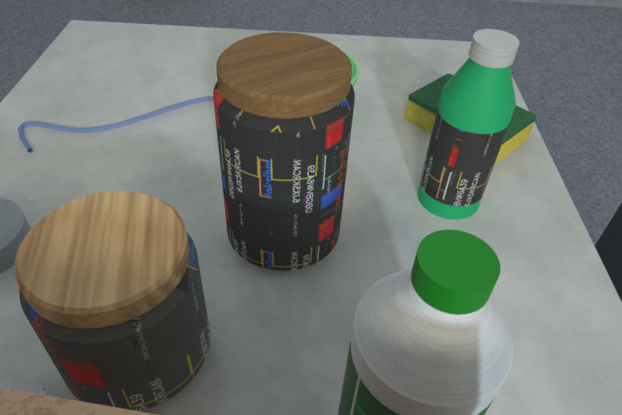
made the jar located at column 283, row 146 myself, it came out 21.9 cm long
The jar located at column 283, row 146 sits 40.3 cm from the camera.
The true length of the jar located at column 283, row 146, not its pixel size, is 21.9 cm.
